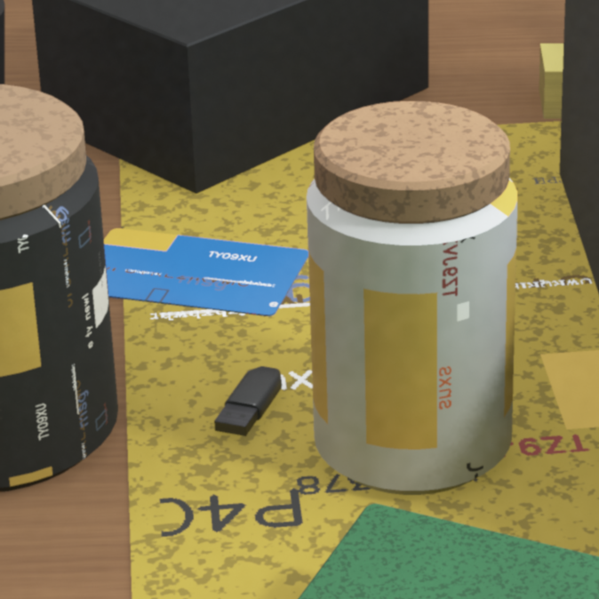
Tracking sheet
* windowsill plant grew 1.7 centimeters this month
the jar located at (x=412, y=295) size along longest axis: 13.2 centimeters
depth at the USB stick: 76.8 centimeters
